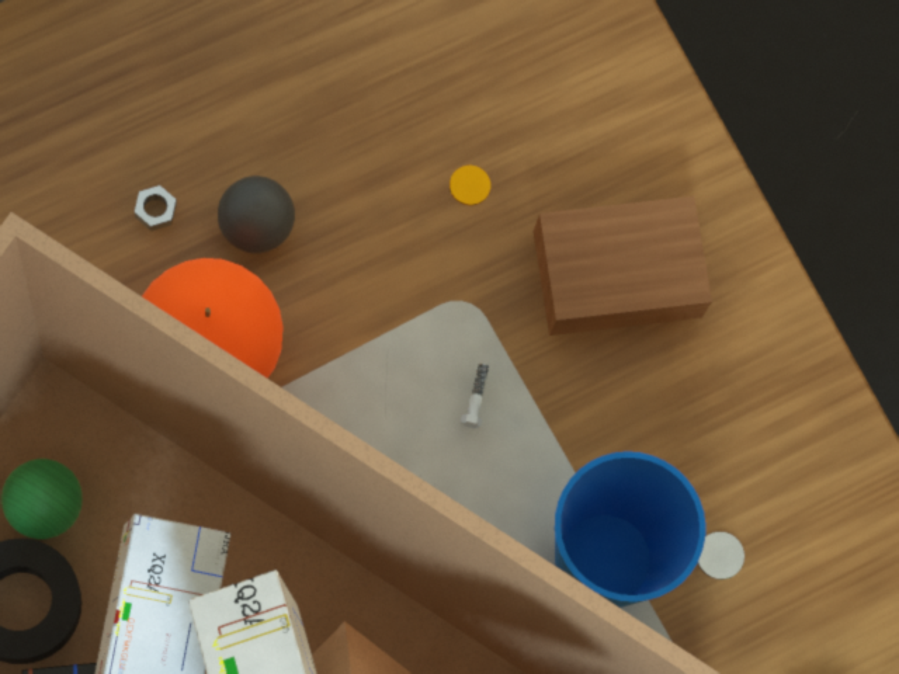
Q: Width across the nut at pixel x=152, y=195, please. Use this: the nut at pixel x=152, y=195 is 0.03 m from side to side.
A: 0.03 m
